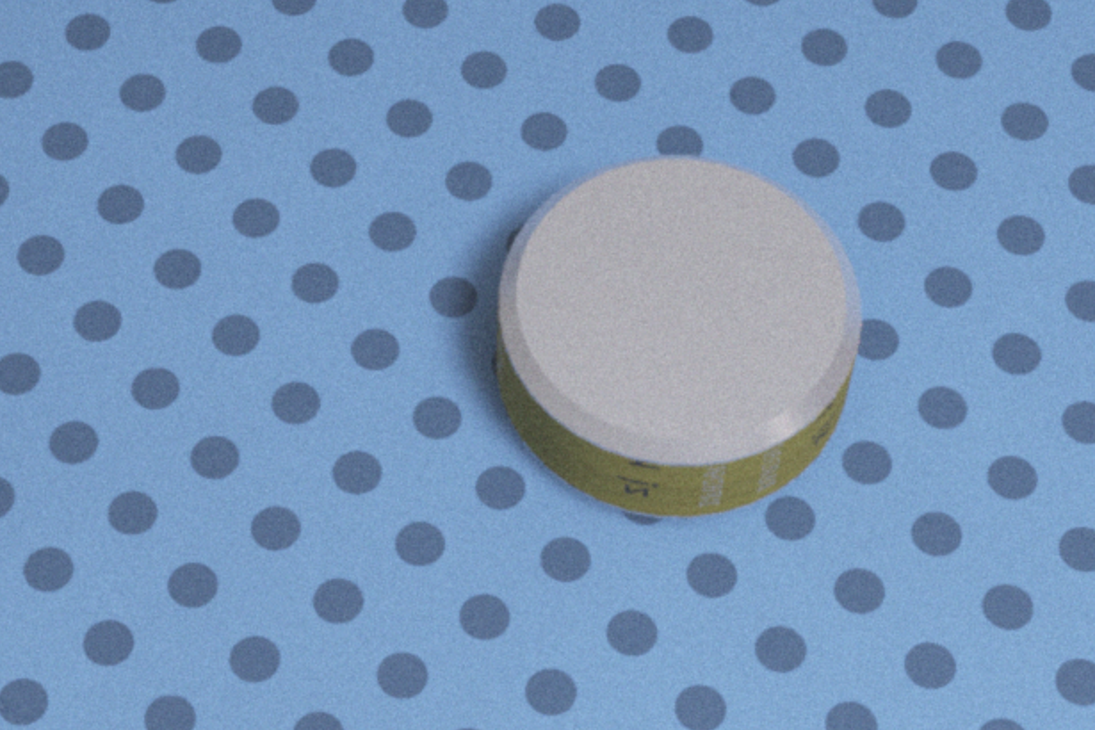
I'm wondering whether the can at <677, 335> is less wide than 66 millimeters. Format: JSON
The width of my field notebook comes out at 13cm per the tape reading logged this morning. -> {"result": false}
